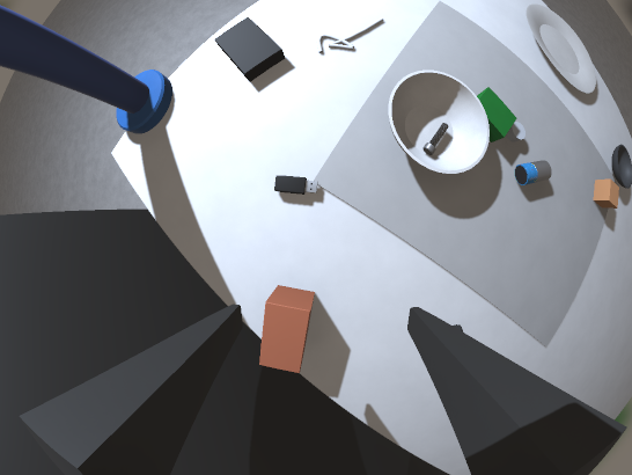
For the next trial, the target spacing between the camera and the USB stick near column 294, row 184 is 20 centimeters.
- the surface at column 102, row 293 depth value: 25.8 centimeters
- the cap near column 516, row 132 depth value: 22.4 centimeters
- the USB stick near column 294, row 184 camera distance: 25.4 centimeters
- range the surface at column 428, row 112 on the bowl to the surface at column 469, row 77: 9.2 centimeters
